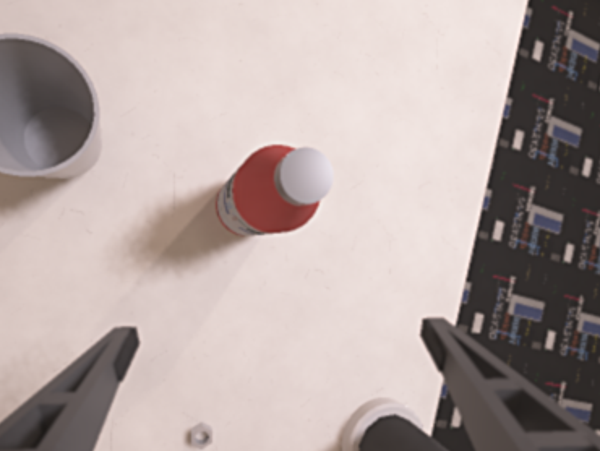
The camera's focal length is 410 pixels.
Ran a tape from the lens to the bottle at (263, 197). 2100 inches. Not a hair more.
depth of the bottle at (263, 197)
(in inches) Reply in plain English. Roughly 9.7 inches. The 2100 inches figure must have the wrong number or unit.
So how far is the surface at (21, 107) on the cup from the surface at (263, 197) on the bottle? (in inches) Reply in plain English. About 8.9 inches.
